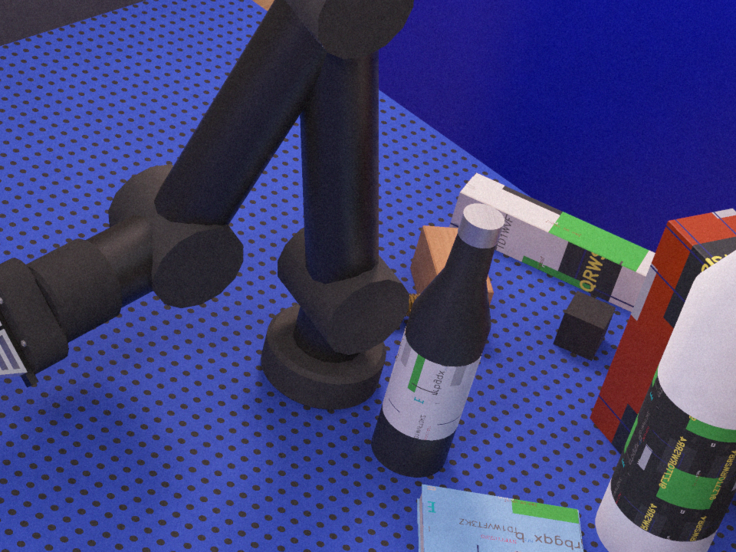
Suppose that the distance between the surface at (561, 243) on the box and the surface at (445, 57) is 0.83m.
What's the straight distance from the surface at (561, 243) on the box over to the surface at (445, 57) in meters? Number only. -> 0.83
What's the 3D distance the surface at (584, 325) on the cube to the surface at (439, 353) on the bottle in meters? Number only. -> 0.35
